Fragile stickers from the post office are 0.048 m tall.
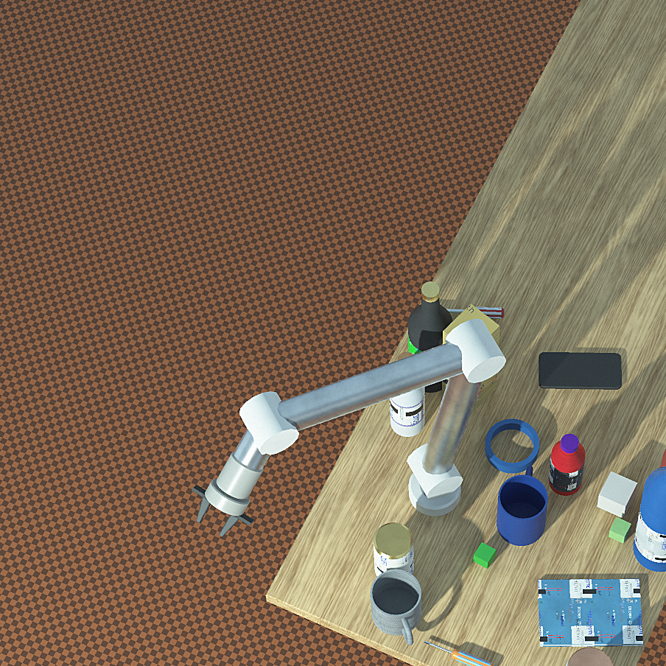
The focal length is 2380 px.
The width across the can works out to 0.06 m.
